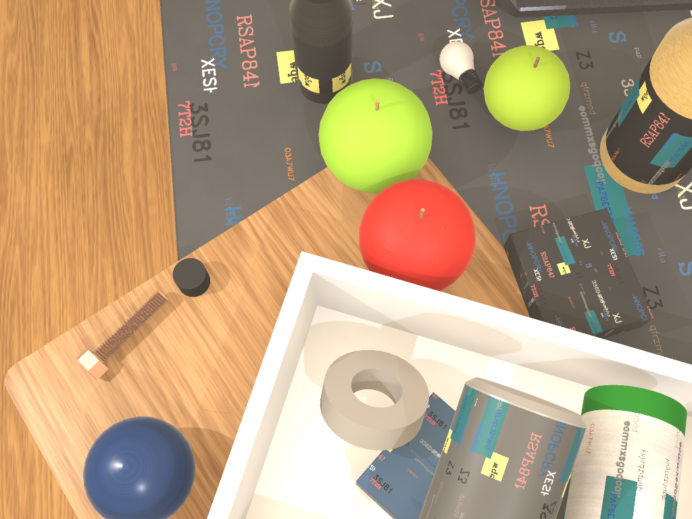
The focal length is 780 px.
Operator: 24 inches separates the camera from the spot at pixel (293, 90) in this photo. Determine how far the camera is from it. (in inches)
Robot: 24 inches.
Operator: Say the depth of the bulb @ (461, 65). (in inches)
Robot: Around 23.3 inches.
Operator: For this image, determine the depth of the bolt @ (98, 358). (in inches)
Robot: Around 20.6 inches.
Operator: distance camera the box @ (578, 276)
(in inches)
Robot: Around 20.8 inches.
